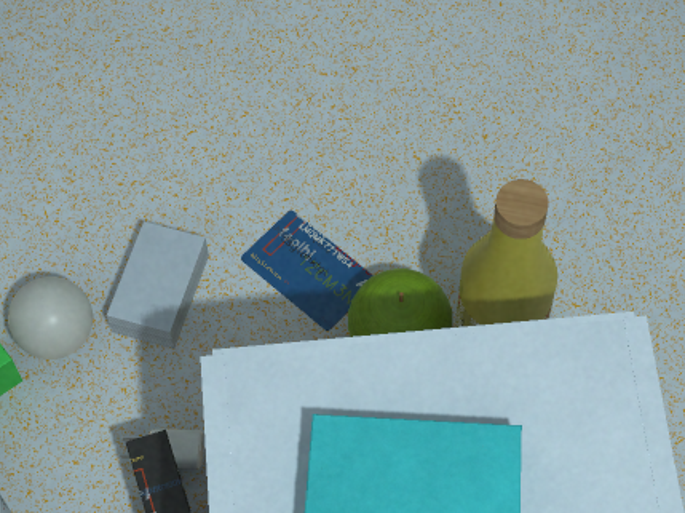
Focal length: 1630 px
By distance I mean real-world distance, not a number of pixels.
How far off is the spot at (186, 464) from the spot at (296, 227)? Around 19.6 cm, point to point.
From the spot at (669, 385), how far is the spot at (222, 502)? 41.6 cm or so.
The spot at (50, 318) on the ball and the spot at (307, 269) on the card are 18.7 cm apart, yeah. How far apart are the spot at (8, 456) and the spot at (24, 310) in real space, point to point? It comes to 10 cm.
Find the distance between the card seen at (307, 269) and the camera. The depth is 116.5 cm.
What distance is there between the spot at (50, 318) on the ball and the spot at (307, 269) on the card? Straight line: 18.7 cm.
